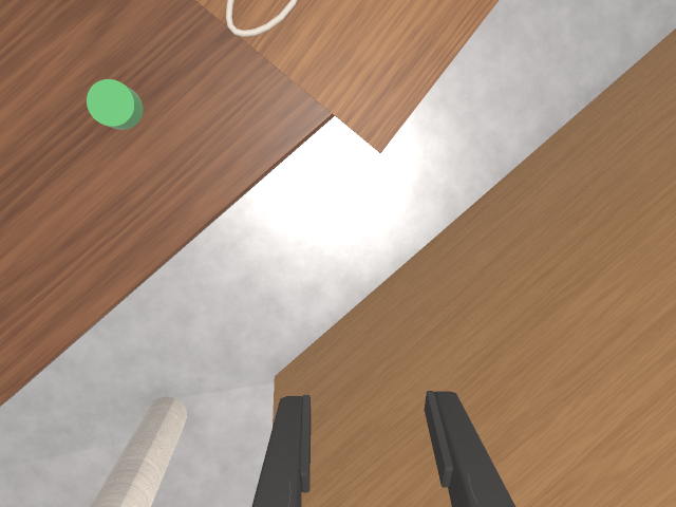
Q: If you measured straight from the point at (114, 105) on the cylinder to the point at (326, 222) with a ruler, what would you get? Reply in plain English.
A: The point at (114, 105) on the cylinder and the point at (326, 222) are 75.1 cm apart.
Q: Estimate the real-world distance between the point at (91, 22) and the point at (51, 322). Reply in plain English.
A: The distance from the point at (91, 22) to the point at (51, 322) is 23.4 cm.
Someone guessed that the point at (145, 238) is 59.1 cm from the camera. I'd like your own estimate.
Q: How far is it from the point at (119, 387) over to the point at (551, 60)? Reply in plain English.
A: Between the point at (119, 387) and the point at (551, 60), the distance is 124 cm.
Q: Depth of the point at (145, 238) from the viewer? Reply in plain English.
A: Relative to the camera, the point at (145, 238) sits at a depth of 37.9 cm.
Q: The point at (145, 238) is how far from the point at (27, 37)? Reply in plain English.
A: The straight-line distance between the point at (27, 37) and the point at (145, 238) is 16.7 cm.
